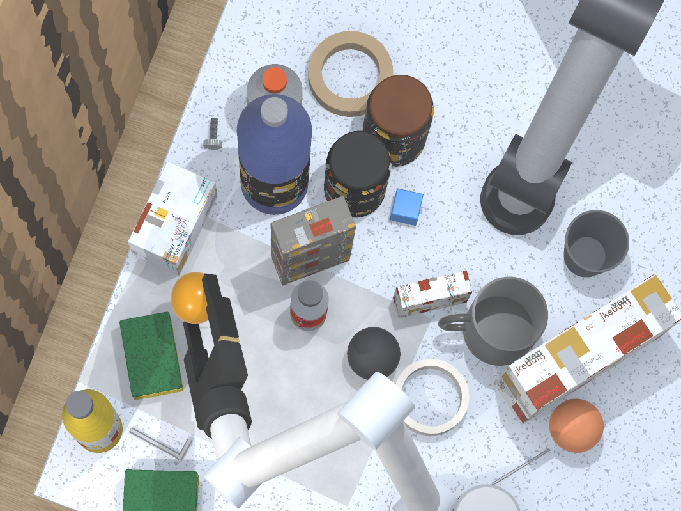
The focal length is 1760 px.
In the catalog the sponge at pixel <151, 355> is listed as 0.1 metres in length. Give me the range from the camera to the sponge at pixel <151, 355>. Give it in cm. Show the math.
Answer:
Actual size = 10.0 cm (from the question)
Endpoints: (144, 316), (158, 395)
Size in pixels = √((158 − 144)² + (395 − 316)²) = 80 px
Distance = focal length × actual size ÷ size in pixels = 1760 × 10.0 ÷ 80 = 220.0 cm
